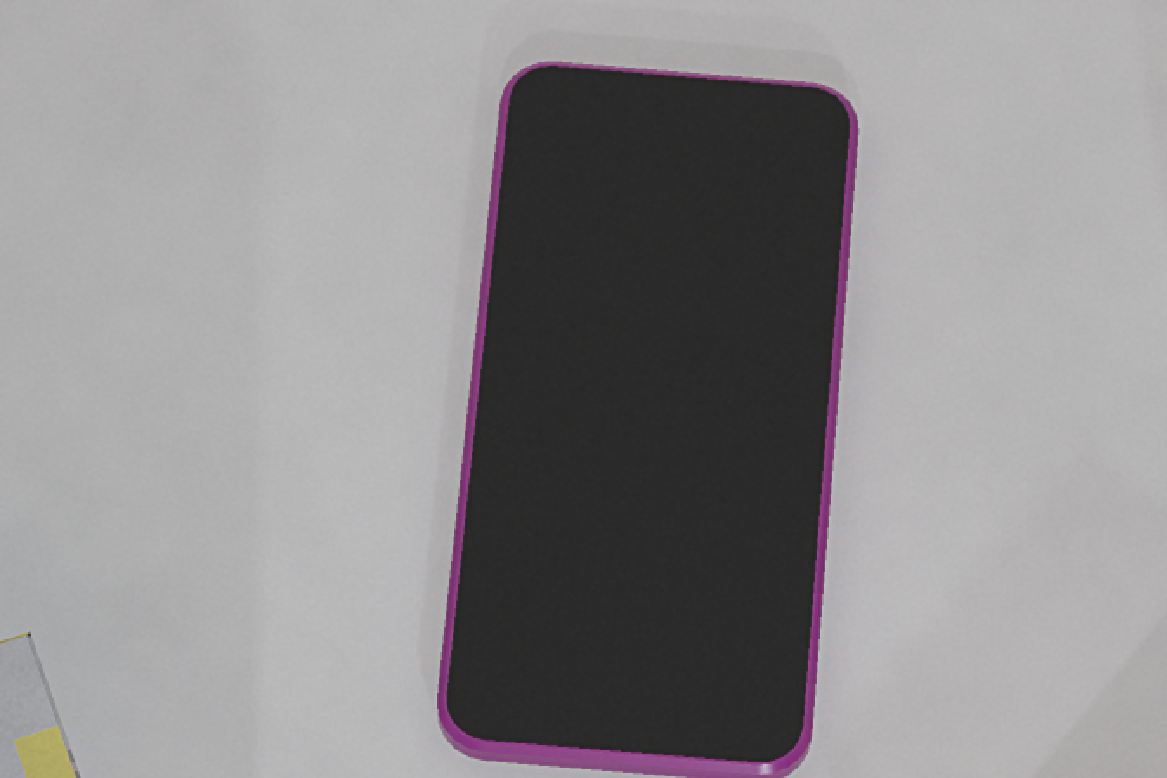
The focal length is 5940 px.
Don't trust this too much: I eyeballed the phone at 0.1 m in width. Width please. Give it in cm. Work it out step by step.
Distance from the camera ≈ 124.4 cm
Opposite edges: (469, 407), (834, 436)
Apparent span = √((834 − 469)² + (436 − 407)²) = 366 px
True span = distance from the camera × apparent span ÷ focal length = 124.4 × 366 ÷ 5940 = 7.7 cm
